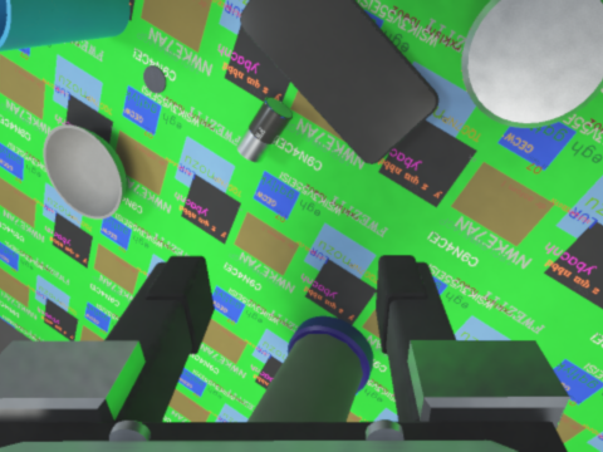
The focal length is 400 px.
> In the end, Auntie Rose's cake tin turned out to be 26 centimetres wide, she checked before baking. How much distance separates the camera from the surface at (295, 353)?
Approximately 38.2 centimetres
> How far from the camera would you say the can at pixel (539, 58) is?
Approximately 22.7 centimetres
